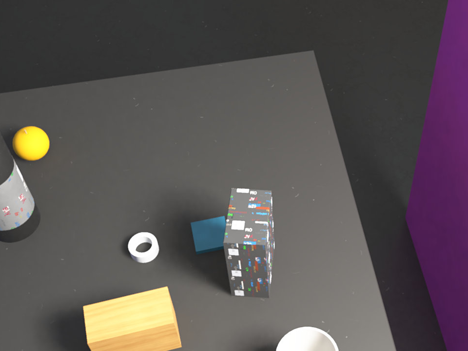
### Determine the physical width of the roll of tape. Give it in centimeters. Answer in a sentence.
The span of the roll of tape from edge to edge is 4.6 centimeters.

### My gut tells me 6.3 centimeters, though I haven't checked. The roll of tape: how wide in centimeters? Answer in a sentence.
Edge to edge, the roll of tape spans 4.6 centimeters.

